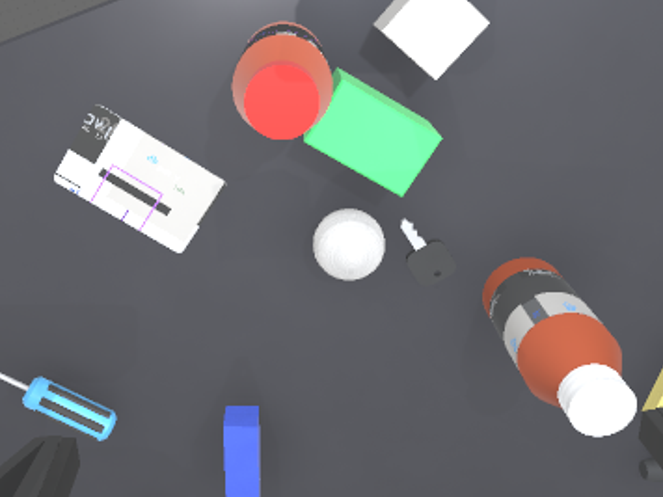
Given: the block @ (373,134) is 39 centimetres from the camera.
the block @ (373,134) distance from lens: 39 centimetres
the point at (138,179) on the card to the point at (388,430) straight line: 27.6 centimetres
